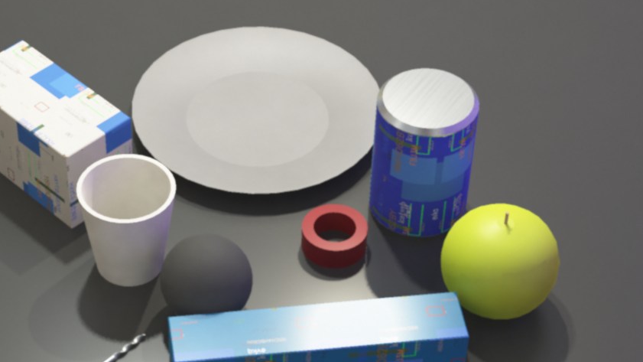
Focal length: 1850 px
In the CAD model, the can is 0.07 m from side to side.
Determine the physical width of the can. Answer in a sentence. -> Edge to edge, the can spans 0.07 m.
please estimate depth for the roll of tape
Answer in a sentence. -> The z-distance from the camera to the roll of tape is 1.32 m.
